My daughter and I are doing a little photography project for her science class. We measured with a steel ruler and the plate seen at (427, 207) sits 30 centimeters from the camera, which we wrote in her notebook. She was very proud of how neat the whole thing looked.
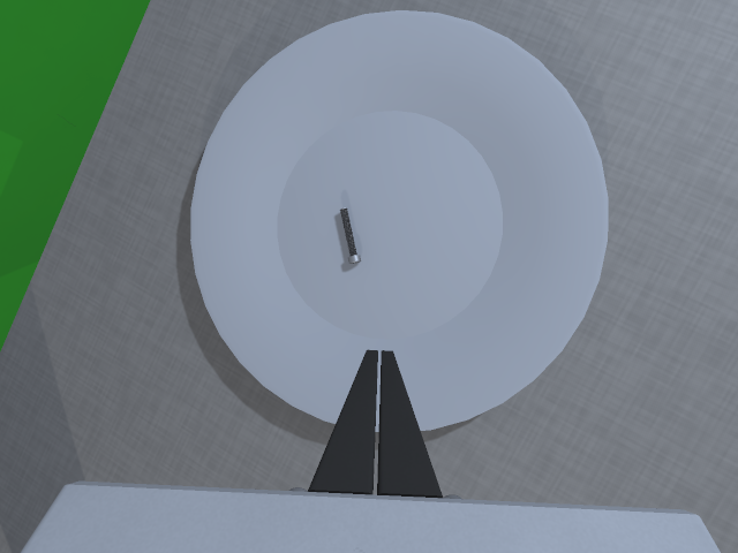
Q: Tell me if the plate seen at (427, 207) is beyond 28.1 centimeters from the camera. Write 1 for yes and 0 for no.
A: 1
